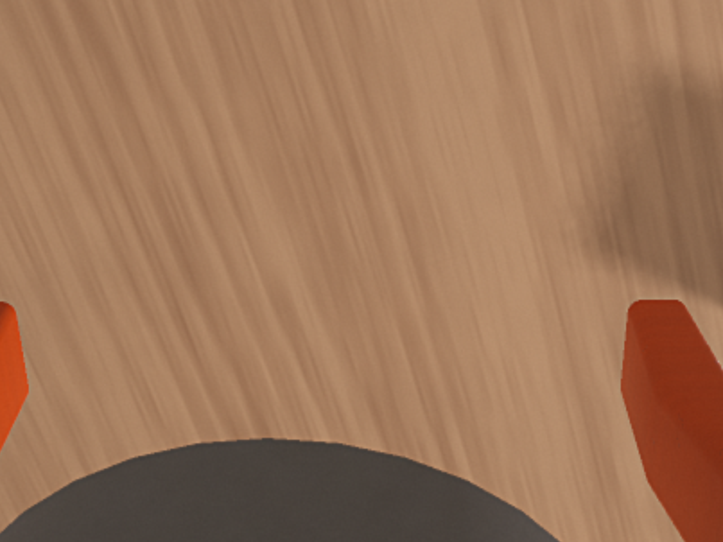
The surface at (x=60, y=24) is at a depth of 29 cm.
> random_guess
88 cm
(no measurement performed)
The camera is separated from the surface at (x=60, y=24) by 29 cm.
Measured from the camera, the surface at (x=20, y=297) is 33 cm away.
